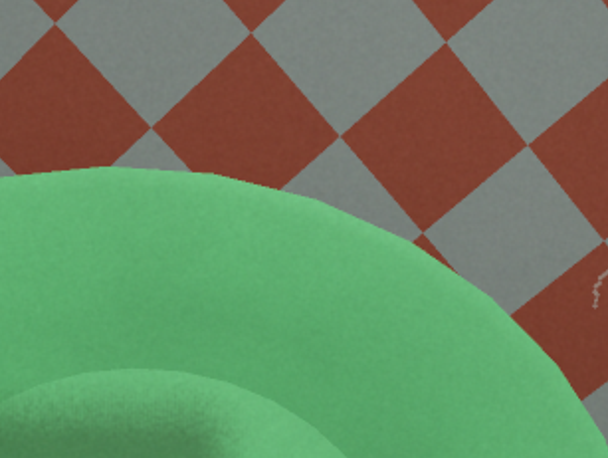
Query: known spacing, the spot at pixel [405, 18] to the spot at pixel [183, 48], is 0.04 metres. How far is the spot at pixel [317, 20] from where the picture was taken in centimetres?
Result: 14cm
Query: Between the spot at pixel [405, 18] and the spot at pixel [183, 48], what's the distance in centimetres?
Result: 4cm
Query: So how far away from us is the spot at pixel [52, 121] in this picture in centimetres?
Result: 13.8cm
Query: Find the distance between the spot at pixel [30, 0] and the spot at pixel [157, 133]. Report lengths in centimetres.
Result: 3.2cm
